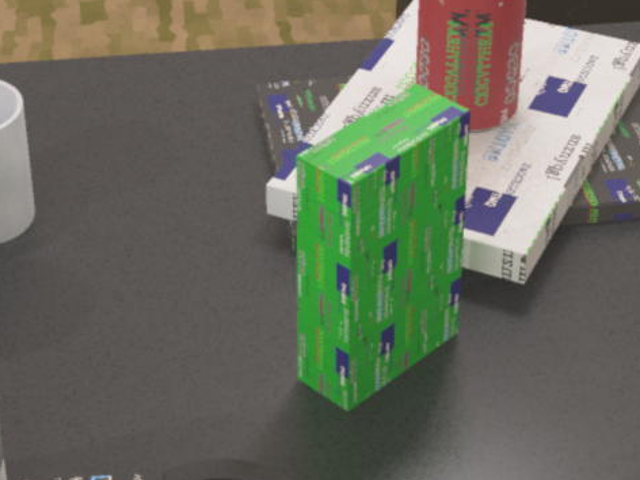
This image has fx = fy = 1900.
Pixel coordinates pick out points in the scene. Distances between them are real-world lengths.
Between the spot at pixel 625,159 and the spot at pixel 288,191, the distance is 8.9 inches.
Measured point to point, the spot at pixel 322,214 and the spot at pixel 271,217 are 8.3 inches apart.
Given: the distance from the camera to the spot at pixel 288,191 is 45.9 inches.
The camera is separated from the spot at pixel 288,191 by 45.9 inches.
